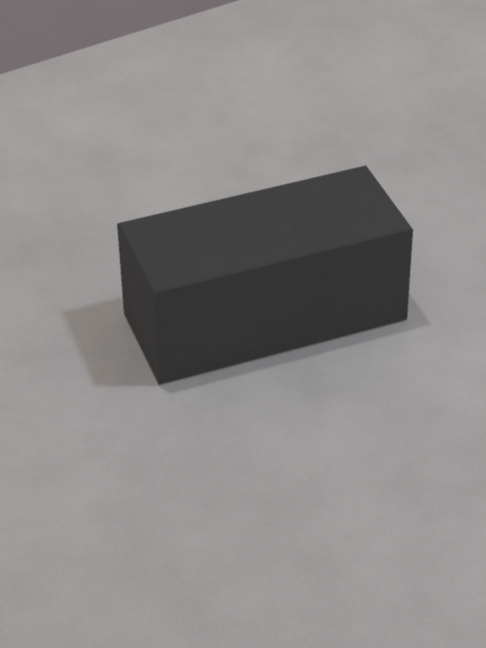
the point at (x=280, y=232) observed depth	64.2 cm
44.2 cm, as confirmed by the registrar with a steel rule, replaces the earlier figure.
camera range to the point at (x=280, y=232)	44.2 cm
